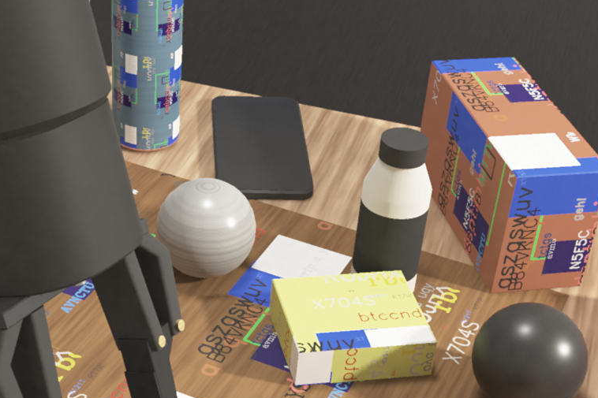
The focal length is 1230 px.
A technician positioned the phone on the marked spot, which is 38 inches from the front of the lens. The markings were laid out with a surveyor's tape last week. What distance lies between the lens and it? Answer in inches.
38 inches
